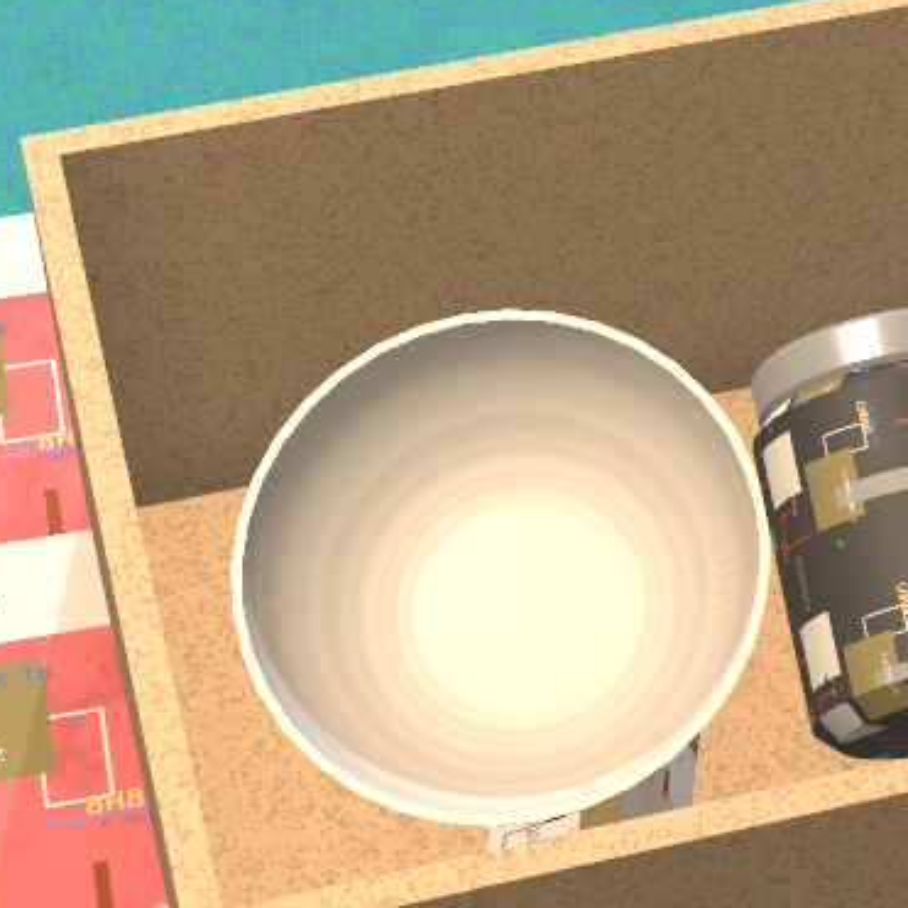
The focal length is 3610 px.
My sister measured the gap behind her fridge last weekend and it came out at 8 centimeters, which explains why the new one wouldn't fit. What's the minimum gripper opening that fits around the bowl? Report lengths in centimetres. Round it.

Roughly 15 centimeters.

